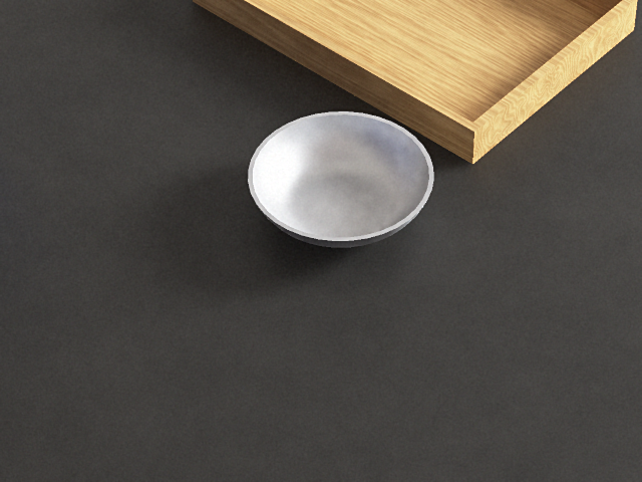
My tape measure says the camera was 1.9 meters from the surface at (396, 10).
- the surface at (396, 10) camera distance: 1.9 meters
